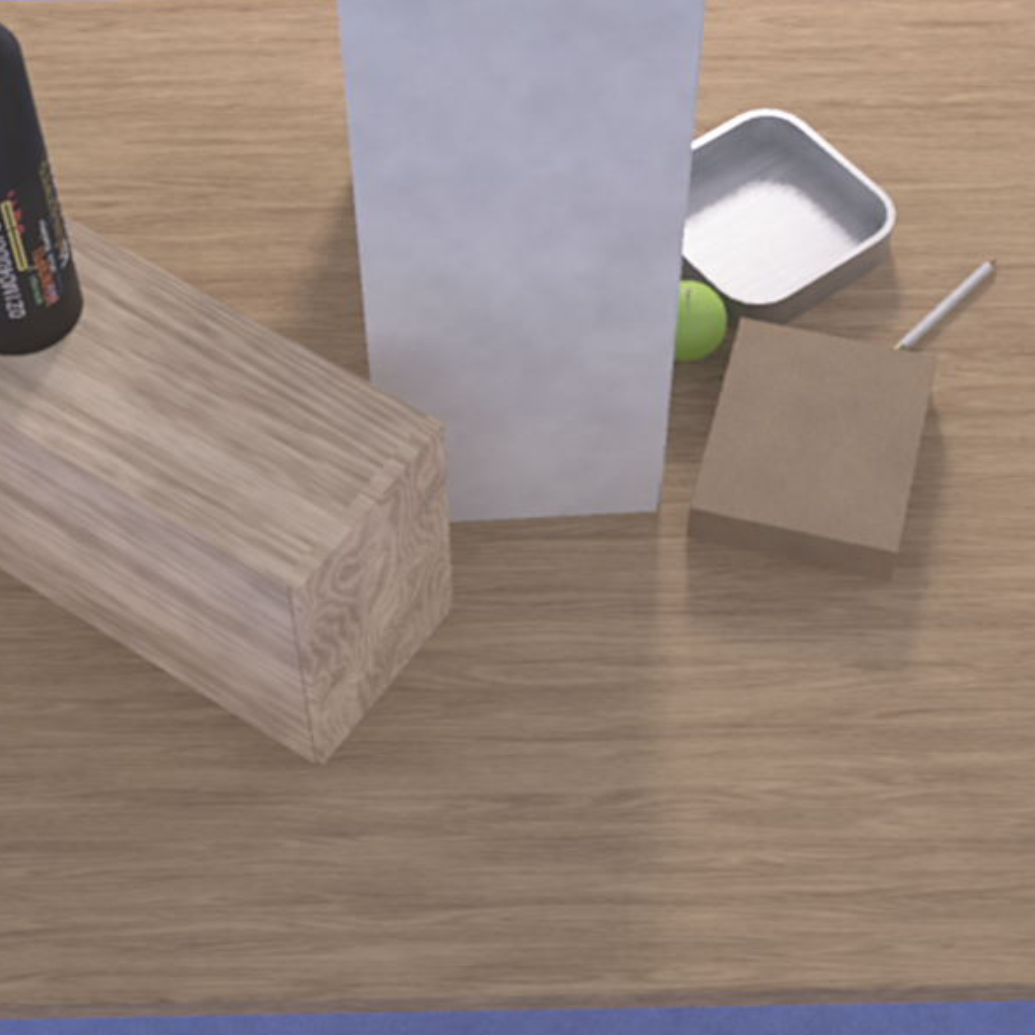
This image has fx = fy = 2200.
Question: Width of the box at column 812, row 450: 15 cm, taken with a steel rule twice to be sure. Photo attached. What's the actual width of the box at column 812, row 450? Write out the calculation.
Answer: Actual size = 15.0 cm (as stated)
There's nothing to calculate: the width is 15.0 cm.
